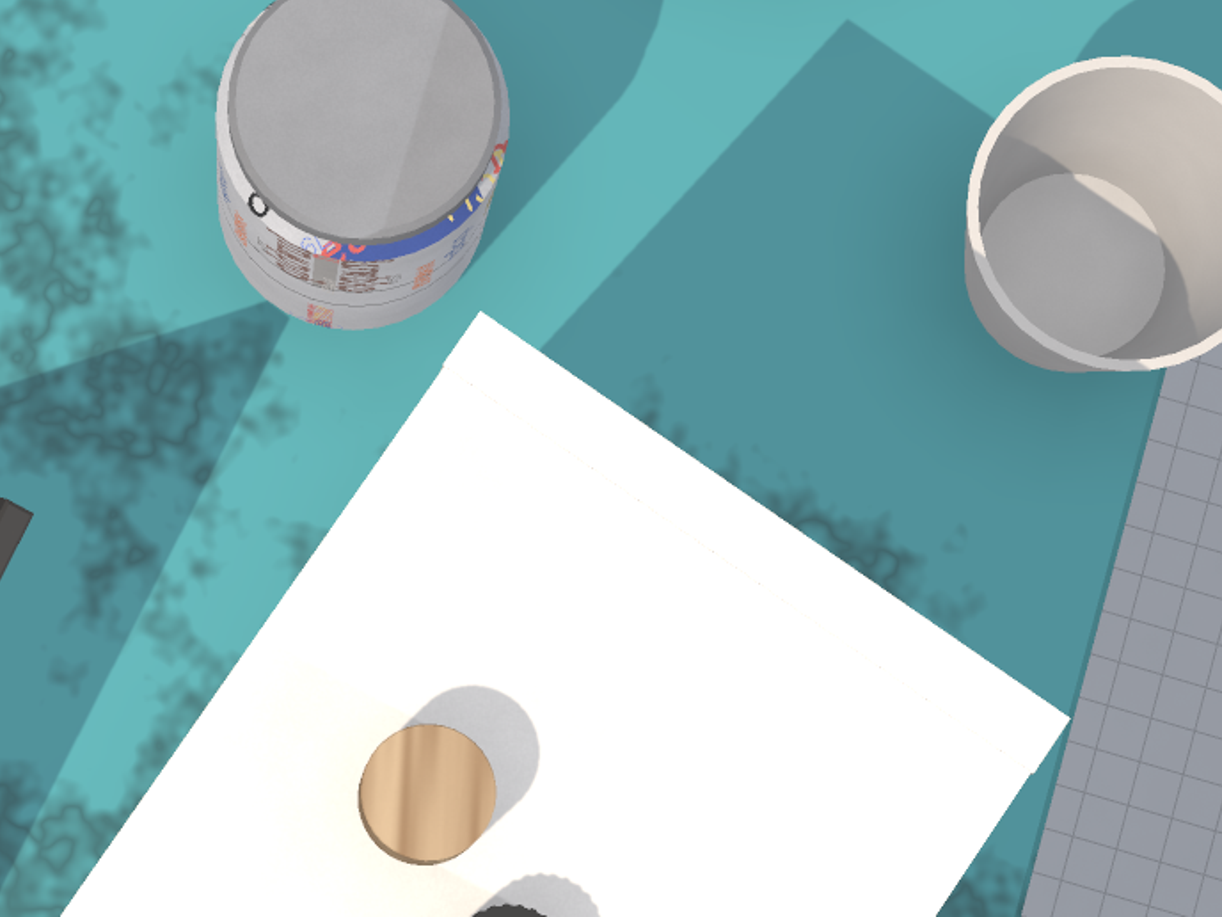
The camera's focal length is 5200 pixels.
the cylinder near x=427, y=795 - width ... 3 centimeters
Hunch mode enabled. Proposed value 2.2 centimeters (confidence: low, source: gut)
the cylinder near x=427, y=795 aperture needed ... 3 centimeters
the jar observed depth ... 134 centimeters
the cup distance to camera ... 149.1 centimeters
